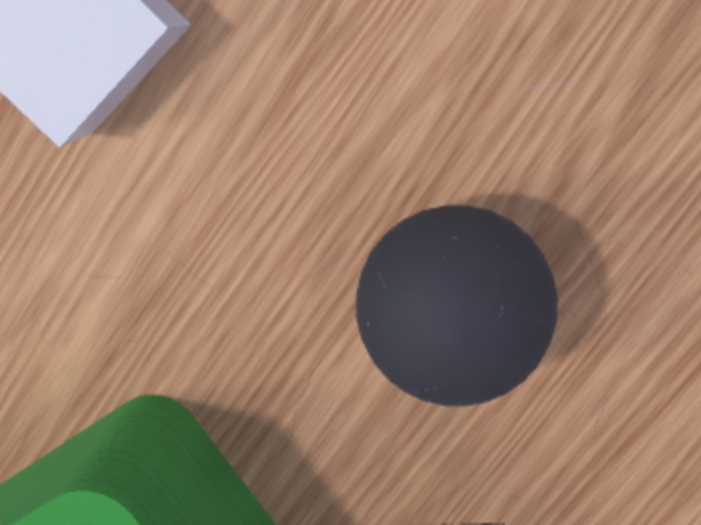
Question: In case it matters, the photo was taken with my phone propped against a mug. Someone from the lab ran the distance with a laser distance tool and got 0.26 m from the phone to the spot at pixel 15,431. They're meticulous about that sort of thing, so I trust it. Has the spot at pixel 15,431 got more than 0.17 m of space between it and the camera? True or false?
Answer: True.

